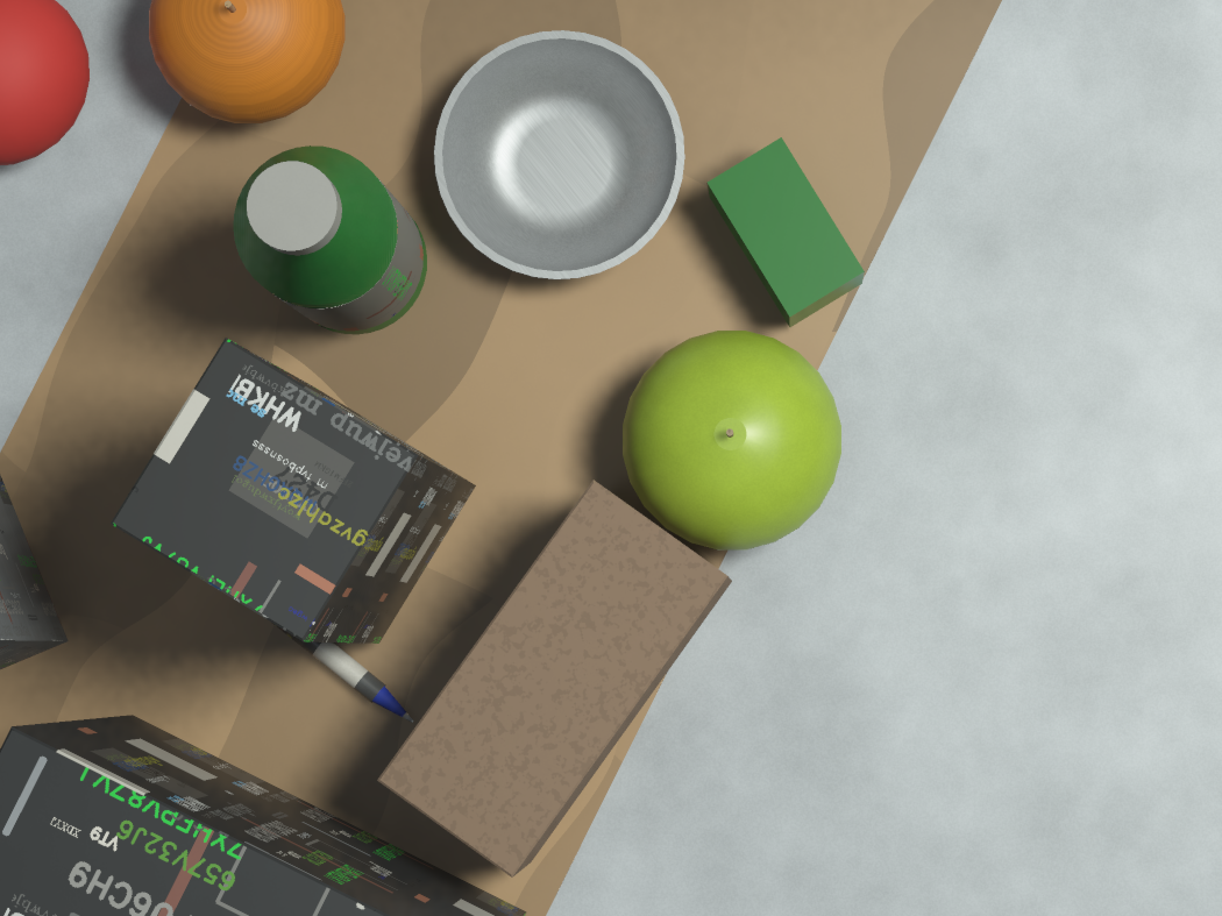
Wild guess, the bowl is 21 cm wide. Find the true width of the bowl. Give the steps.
Distance from the camera ≈ 127.6 cm
Edges: (434, 154), (683, 154)
Size in pixels = 683 - 434 = 249 px
Focal length ≈ 3420 px
Actual size = distance from the camera × size in pixels / focal length = 127.6 × 249 / 3420 = 9.3 cm
